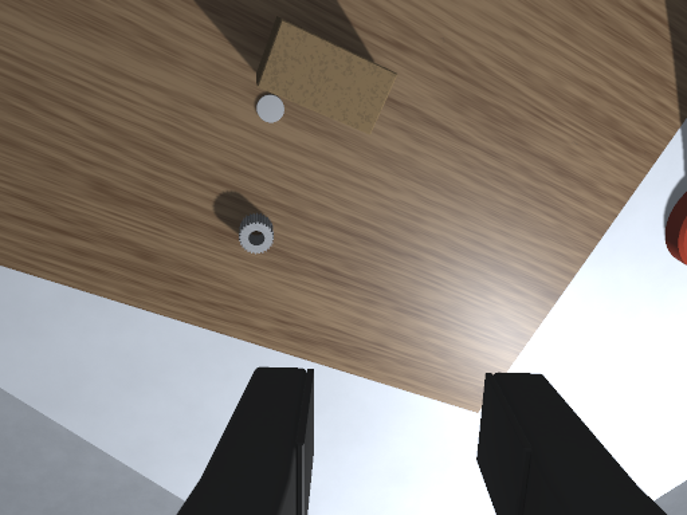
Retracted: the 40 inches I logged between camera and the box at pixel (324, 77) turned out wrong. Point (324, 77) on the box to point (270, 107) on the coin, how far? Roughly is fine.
Around 3 inches
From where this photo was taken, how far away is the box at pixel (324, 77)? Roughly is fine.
Around 13 inches
